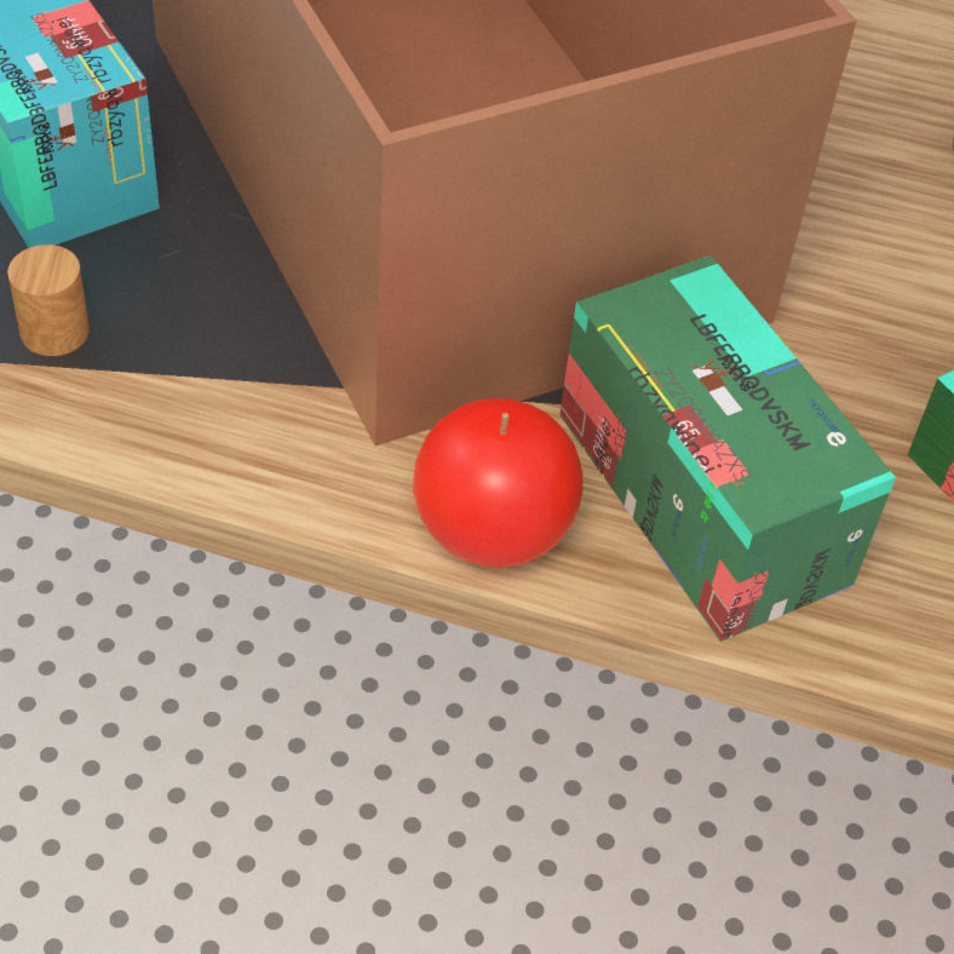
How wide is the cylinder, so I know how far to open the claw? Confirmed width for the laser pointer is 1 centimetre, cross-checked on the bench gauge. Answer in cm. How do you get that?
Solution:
Distance ≈ 78.3 cm
Endpoints: (14, 307), (82, 293)
Size in the image = √((82 − 14)² + (307 − 293)²) = 69 px
Focal length ≈ 1800 px
Real size = distance × size in the image / focal length = 78.3 × 69 / 1800 = 3.0 cm
